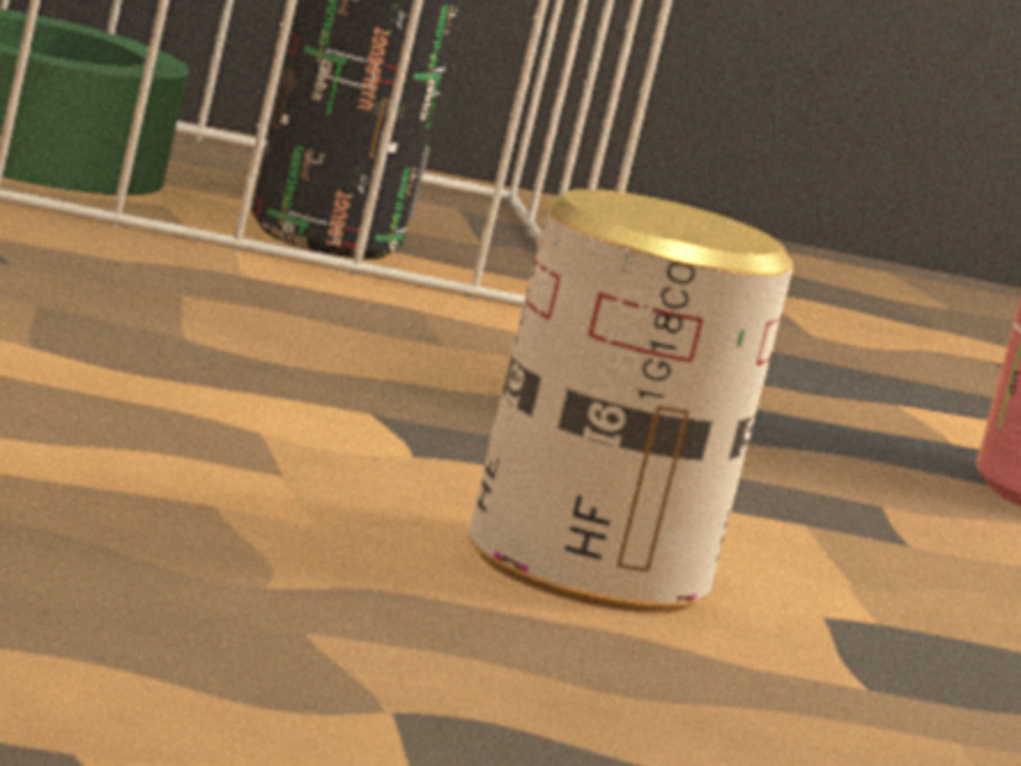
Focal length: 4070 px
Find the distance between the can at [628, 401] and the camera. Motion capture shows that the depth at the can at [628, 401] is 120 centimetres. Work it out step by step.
Distance from the camera = 120.0 cm (given)
There's nothing to calculate: the depth is 120.0 cm.
